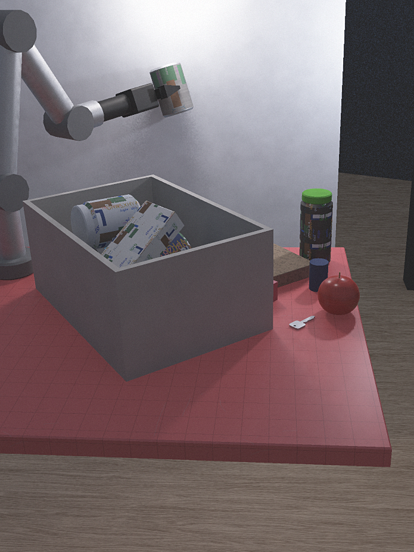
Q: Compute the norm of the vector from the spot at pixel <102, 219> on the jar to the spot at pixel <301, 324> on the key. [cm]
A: Estimated: 35.8 cm.
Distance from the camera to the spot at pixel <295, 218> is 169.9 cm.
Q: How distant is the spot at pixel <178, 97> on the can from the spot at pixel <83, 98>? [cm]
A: 25.7 cm
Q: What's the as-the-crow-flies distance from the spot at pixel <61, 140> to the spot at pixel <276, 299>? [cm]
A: It comes to 79.1 cm.
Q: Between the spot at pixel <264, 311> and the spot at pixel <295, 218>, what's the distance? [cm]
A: 68.5 cm
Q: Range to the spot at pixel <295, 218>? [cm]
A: The depth is 169.9 cm.
